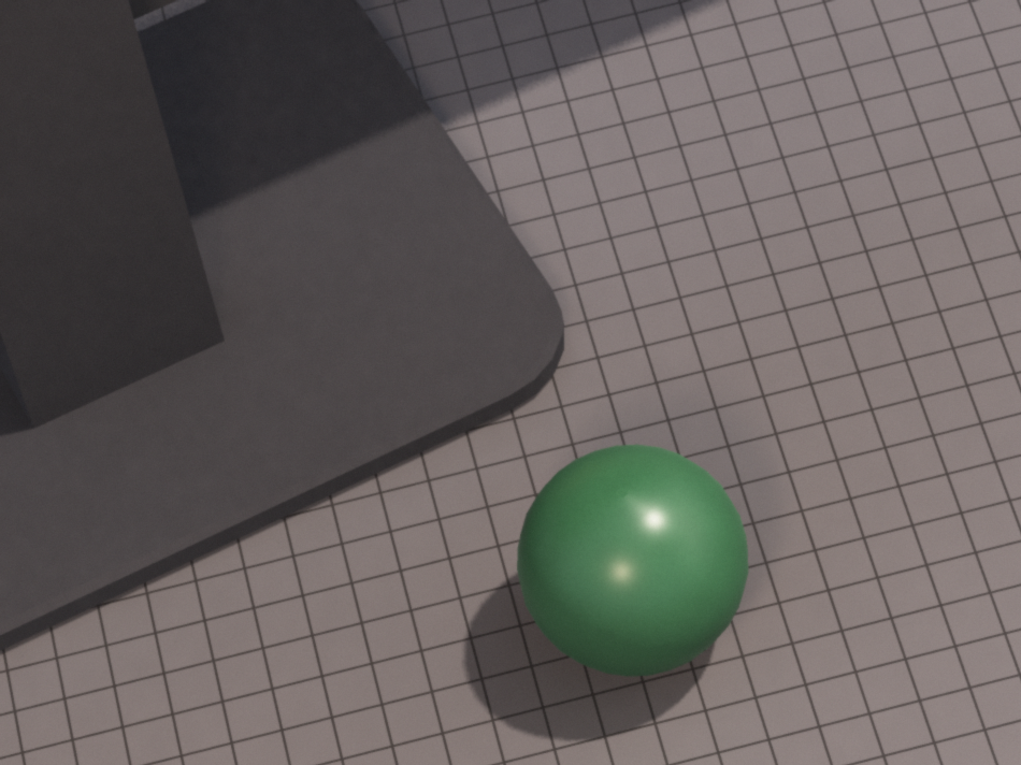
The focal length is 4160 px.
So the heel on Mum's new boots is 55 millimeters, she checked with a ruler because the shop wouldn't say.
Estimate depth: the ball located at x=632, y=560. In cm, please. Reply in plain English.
It's about 99.3 cm away.
